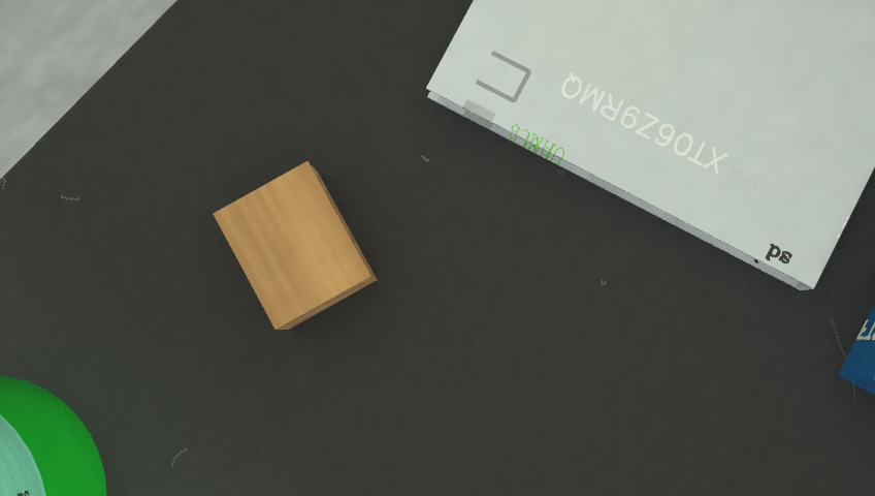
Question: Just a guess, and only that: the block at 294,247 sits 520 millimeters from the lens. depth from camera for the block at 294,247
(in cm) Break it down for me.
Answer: True size: about 3.2 cm
Edges: (245, 274), (343, 220)
Size in pixels = sqrt((343 - 245)^2 + (274 - 220)^2) = 112 px
Focal length: about 930 px
Depth = focal length * true size / size in pixels = 930 * 3.2 / 112 = 26.6 cm
